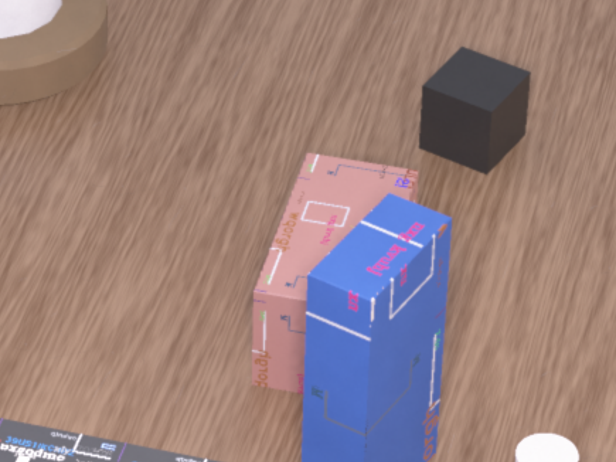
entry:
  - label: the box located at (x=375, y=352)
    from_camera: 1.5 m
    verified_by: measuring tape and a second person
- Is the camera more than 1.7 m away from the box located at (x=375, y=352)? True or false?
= false
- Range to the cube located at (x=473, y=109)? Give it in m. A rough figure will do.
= 1.8
